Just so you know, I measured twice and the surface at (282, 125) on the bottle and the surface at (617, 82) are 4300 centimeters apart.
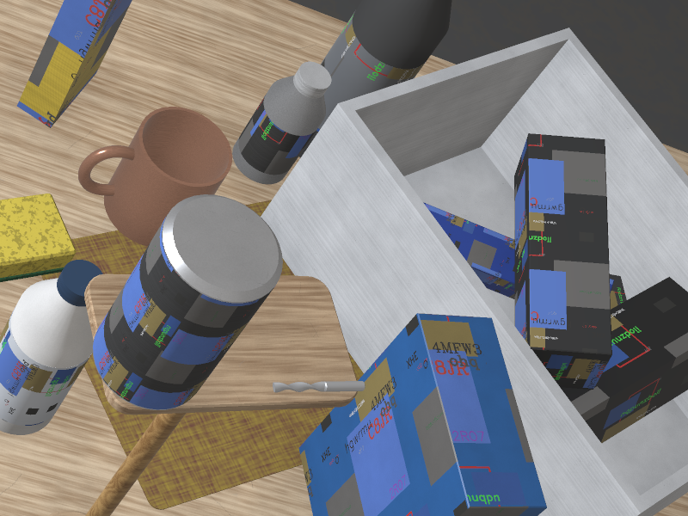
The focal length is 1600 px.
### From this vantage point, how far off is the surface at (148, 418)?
The camera is 125.1 centimeters from the surface at (148, 418).

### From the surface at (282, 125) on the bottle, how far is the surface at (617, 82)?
That 4300 centimeters doesn't fit this picture. I'd estimate 152.5 centimeters.

